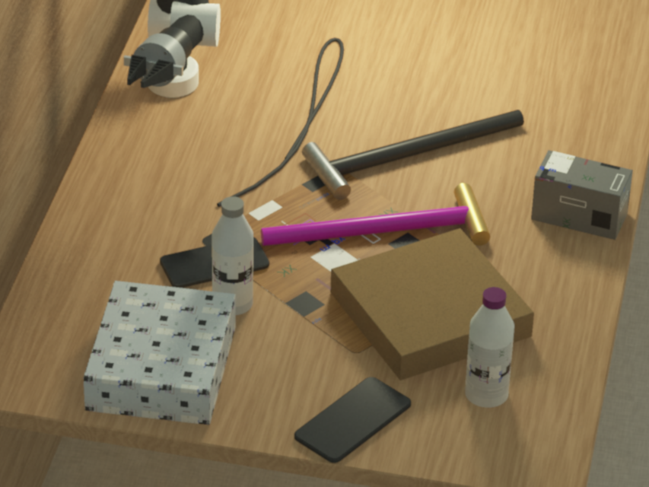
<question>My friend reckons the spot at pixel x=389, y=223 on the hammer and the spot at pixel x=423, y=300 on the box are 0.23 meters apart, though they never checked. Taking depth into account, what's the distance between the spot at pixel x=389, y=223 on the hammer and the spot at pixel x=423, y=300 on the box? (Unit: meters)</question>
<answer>0.2 meters</answer>
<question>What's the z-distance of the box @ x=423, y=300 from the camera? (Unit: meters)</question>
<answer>3.59 meters</answer>
